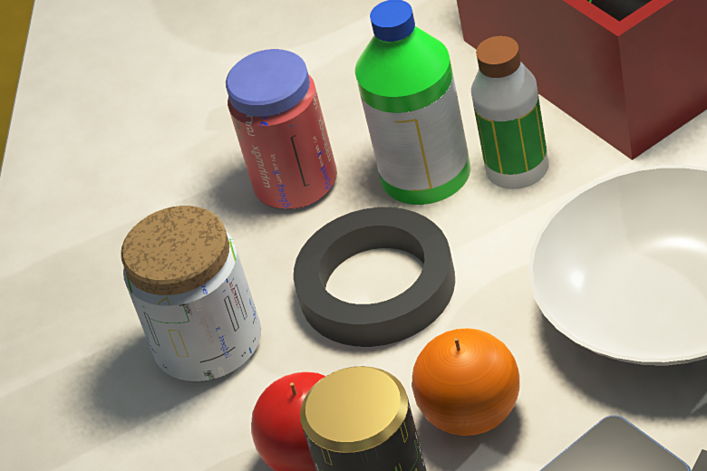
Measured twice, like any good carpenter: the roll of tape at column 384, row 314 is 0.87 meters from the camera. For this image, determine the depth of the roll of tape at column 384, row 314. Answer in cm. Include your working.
Depth = 87.0 cm (from the question)
So the depth is 87.0 cm.
